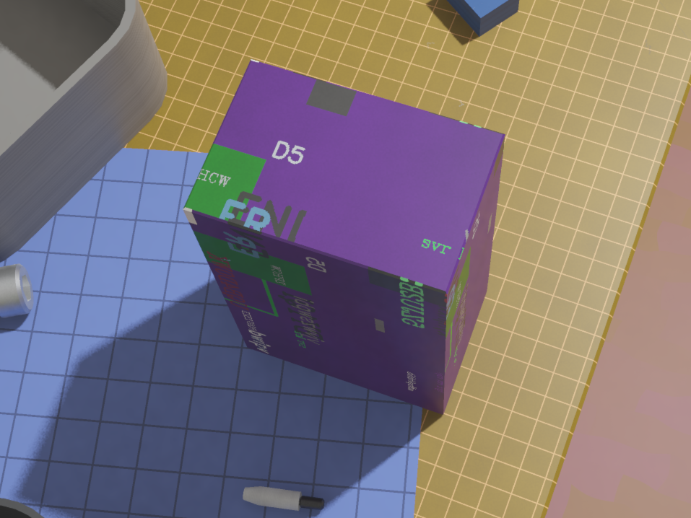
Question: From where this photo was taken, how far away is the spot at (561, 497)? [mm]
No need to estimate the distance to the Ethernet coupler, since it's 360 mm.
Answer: 1252

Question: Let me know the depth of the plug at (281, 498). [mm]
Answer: 551

